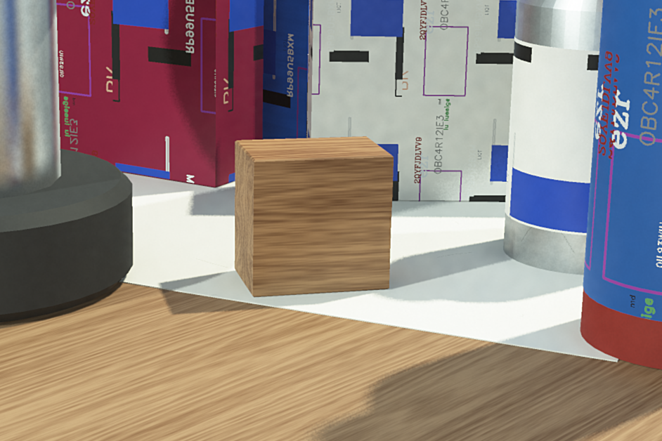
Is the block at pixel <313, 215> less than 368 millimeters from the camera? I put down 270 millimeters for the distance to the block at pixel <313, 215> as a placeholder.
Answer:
no
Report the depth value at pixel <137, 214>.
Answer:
600 millimeters
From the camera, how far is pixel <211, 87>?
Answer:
635 millimeters
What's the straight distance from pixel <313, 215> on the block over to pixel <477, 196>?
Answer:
153 millimeters
